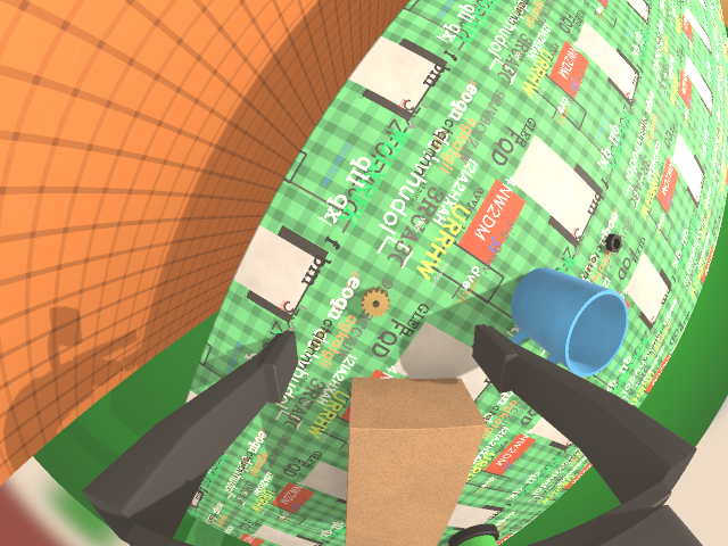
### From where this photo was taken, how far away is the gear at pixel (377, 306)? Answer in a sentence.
Relative to the camera, the gear at pixel (377, 306) sits at a depth of 0.26m.

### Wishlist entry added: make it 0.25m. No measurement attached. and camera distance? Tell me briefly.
The scene depth at the gear at pixel (377, 306) is 0.26m.

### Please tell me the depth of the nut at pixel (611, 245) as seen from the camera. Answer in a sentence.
Along the camera's viewing axis, the nut at pixel (611, 245) is 0.25m out.

